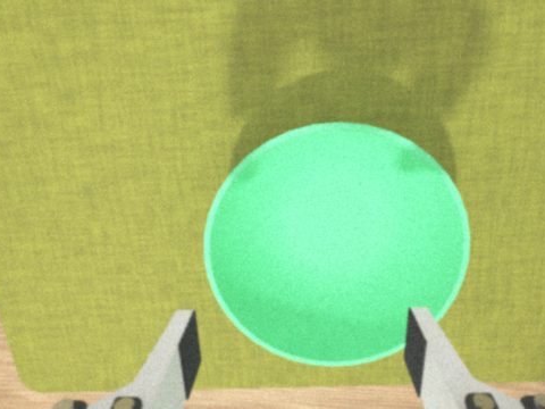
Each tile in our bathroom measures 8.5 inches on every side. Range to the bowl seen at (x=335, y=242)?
9.9 inches
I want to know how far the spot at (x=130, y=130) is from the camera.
9.6 inches
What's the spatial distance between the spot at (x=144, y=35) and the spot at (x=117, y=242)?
5.4 inches
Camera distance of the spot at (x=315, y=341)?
9.3 inches
